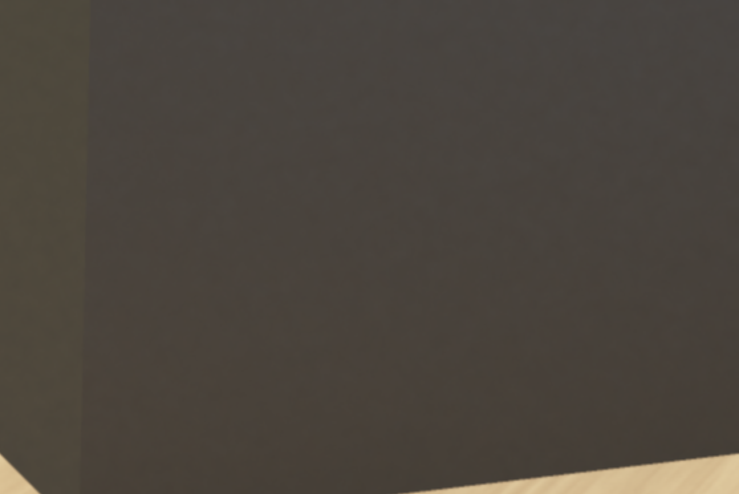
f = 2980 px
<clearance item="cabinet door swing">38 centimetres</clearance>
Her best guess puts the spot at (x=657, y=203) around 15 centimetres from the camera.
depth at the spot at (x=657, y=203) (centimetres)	38
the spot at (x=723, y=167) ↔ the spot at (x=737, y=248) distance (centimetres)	1.1
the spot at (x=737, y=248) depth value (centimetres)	38.7
